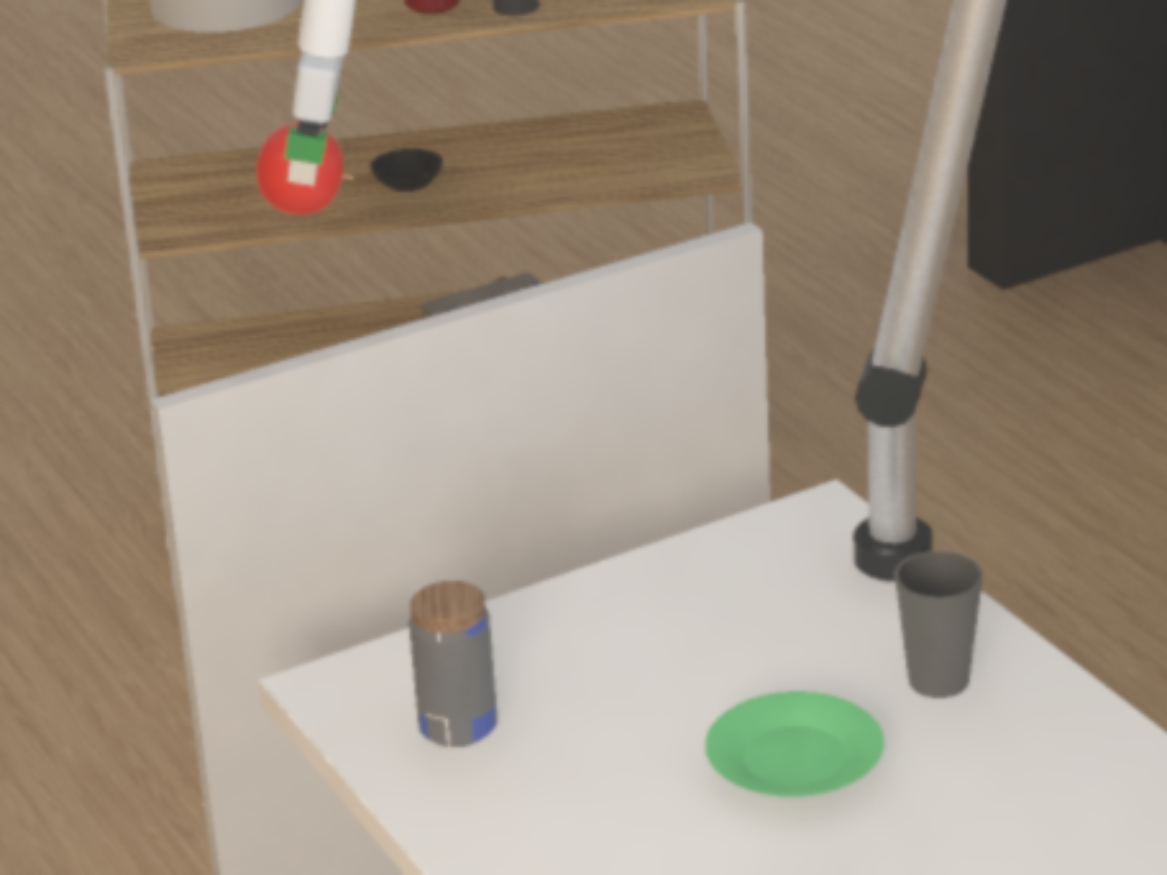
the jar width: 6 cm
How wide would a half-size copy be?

3 cm

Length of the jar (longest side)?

~13 cm

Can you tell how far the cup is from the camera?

~236 cm

